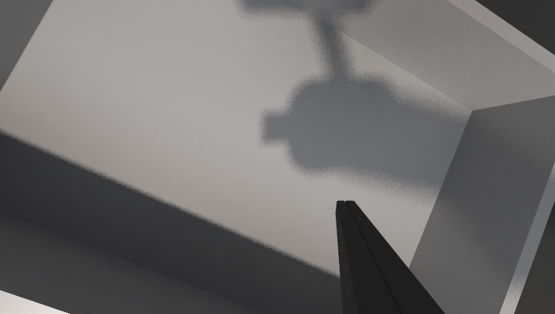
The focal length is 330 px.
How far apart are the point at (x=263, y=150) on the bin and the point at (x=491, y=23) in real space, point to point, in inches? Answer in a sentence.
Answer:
A string stretched from the point at (x=263, y=150) on the bin to the point at (x=491, y=23) would measure 5.2 in.
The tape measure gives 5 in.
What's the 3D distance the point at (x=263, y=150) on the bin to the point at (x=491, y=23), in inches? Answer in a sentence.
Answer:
Taking depth into account, the point at (x=263, y=150) on the bin and the point at (x=491, y=23) are 5 in apart.
